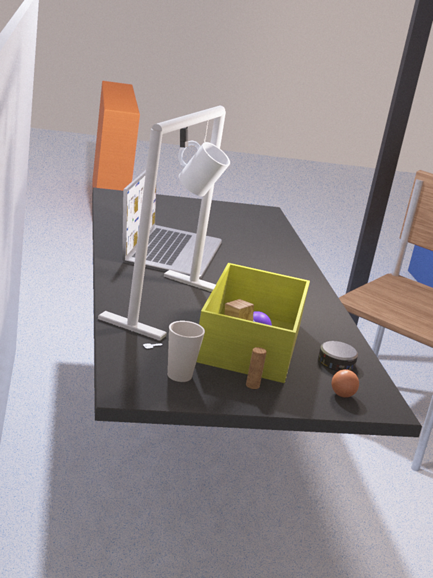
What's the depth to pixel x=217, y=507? Roughly 233 cm
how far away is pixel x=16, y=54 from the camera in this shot Roughly 177 cm
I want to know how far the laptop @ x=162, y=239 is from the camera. Roughly 236 cm
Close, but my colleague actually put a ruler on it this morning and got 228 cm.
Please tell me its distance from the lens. 228 cm
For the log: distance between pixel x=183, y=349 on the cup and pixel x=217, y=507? Roughly 85 cm
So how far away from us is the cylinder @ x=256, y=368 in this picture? Roughly 160 cm
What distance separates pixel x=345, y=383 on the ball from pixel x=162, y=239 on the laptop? Roughly 85 cm
